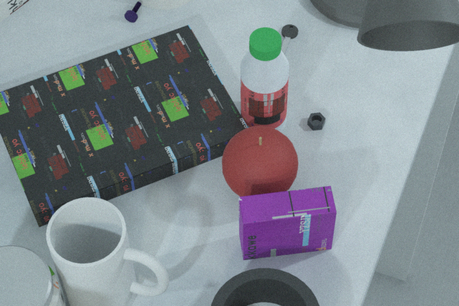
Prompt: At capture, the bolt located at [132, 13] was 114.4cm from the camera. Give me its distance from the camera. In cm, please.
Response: 114.4cm

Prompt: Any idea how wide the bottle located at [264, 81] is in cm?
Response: 4.5cm

